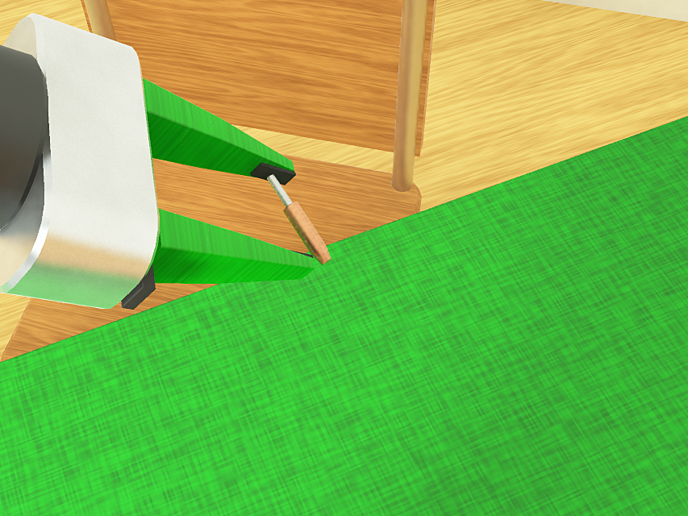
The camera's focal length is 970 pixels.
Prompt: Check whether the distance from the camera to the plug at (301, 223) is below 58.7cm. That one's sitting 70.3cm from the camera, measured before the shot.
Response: no

